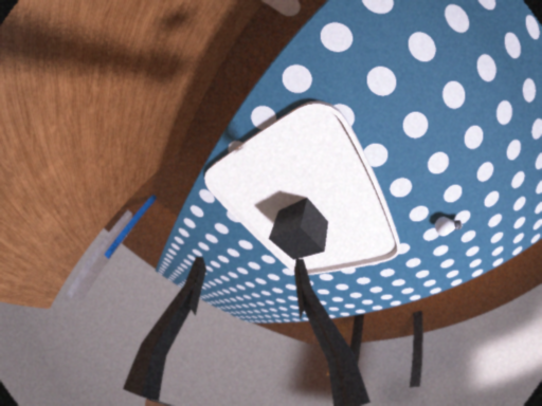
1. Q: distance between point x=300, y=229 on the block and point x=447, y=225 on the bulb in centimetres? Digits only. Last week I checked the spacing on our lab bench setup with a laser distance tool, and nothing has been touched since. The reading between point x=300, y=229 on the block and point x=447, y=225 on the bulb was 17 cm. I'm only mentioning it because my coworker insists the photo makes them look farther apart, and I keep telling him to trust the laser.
17
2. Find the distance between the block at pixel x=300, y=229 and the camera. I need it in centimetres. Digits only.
18.8
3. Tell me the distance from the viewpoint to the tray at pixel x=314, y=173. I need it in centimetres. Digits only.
19.3
